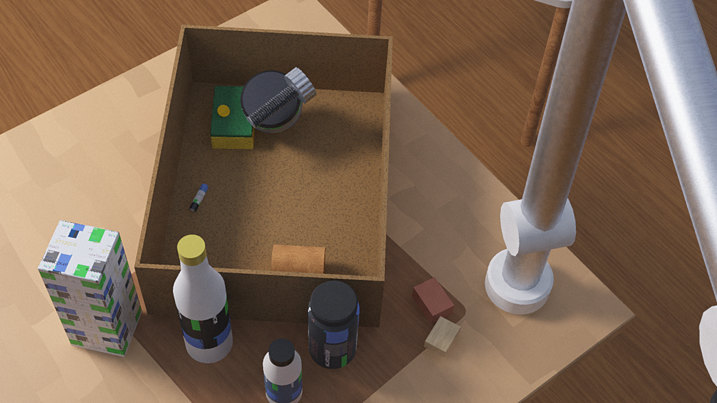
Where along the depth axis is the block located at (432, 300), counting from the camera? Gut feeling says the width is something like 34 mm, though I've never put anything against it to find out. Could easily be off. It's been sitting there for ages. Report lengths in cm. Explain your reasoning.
True span ≈ 3.9 cm
Endpoints: (420, 308), (445, 292)
Span in the image = √((445 - 420)² + (308 - 292)²) = 30 px
Focal length ≈ 1030 px
Depth = focal length · true span / span in the image = 1030 · 3.9 / 30 = 133.9 cm
